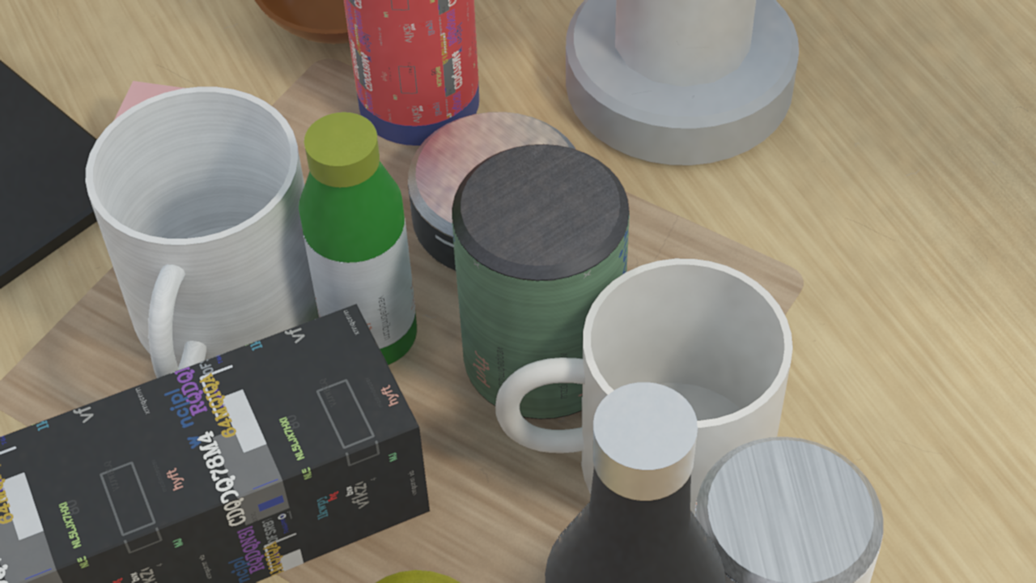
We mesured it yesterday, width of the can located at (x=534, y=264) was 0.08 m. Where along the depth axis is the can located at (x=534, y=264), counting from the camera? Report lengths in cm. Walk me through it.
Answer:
True size ~ 8.0 cm (from the question)
Opposite edges: (456, 279), (626, 265)
Size in pixels = sqrt((626 - 456)**2 + (279 - 265)**2) = 171 px
Focal length ~ 1680 px
Distance from the camera = focal length * true size / size in pixels = 1680 * 8.0 / 171 = 78.6 cm
